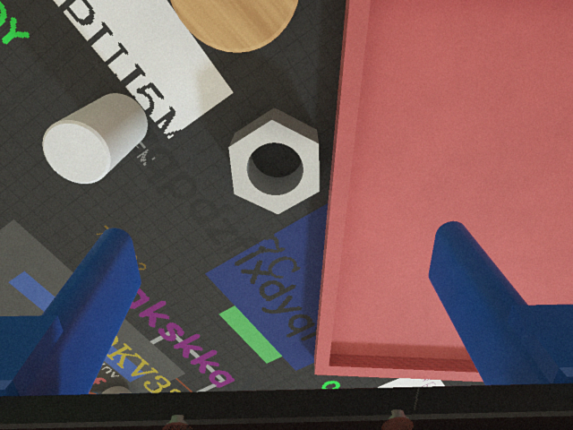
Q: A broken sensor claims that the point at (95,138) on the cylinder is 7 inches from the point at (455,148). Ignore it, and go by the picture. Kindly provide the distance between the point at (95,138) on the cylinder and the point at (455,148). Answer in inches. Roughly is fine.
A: 6 inches
